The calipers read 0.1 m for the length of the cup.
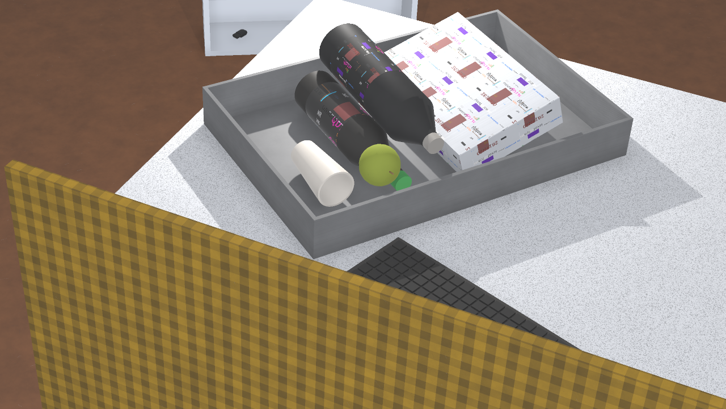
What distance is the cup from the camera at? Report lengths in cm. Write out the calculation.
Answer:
Physical size ≈ 10.0 cm (your figure)
Opposite edges: (294, 147), (345, 199)
Apparent size = √((345 − 294)² + (199 − 147)²) = 73 px
Focal length ≈ 1320 px
Distance = focal length × physical size ÷ apparent size = 1320 × 10.0 ÷ 73 = 180.8 cm
